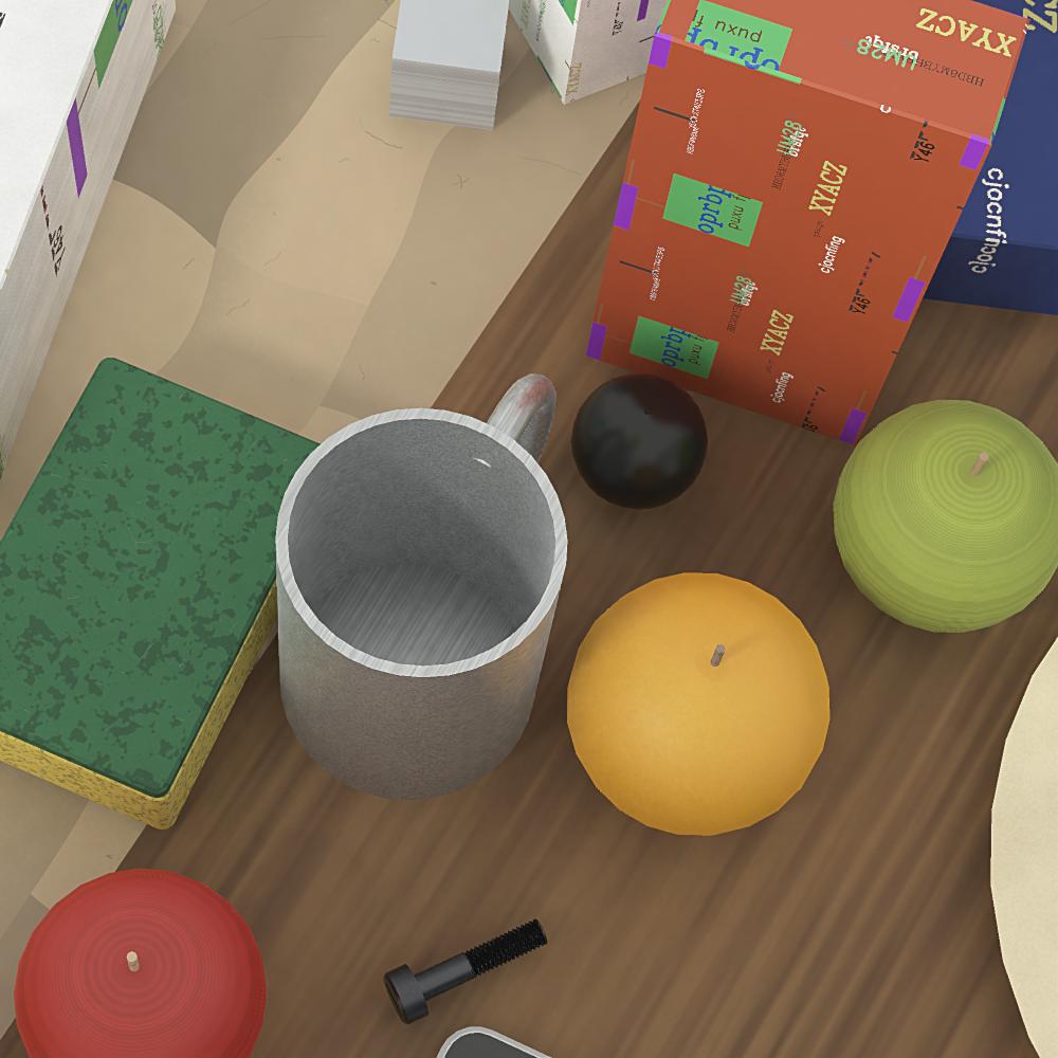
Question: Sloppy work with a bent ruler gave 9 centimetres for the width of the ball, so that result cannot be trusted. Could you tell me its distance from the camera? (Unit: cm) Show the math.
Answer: Real span ~ 3.9 cm
Edge pixels: (591, 489), (687, 393)
Apparent span = sqrt((687 - 591)**2 + (489 - 393)**2) = 136 px
Focal length ~ 2630 px
Depth = focal length * real span / apparent span = 2630 * 3.9 / 136 = 75.4 cm
